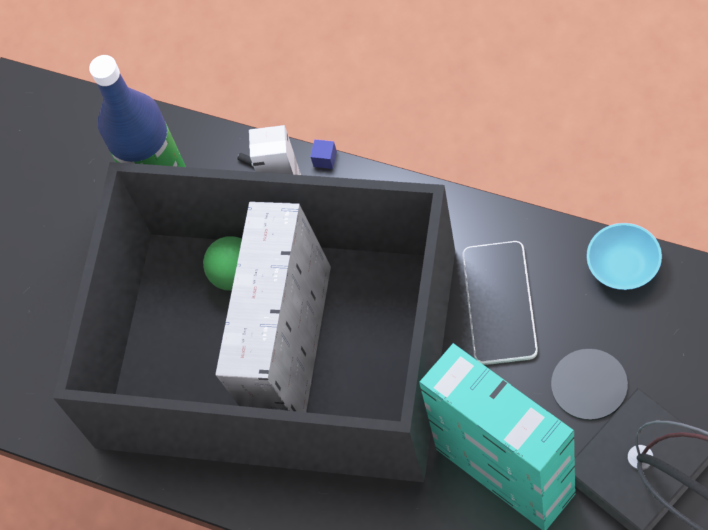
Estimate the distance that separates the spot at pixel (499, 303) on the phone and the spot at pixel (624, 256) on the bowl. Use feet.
0.5
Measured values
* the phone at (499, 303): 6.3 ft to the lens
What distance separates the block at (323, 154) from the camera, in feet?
6.6
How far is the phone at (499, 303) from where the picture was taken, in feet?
6.3
